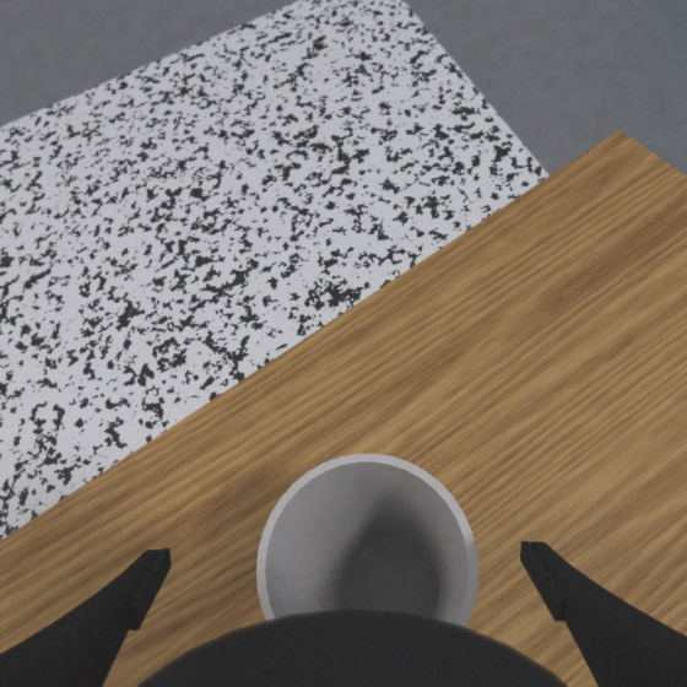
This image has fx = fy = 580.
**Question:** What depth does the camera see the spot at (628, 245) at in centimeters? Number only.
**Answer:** 33.8

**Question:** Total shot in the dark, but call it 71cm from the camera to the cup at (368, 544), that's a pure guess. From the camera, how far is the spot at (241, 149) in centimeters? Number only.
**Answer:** 42.7

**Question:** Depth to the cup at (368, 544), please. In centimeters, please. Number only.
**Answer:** 28.2

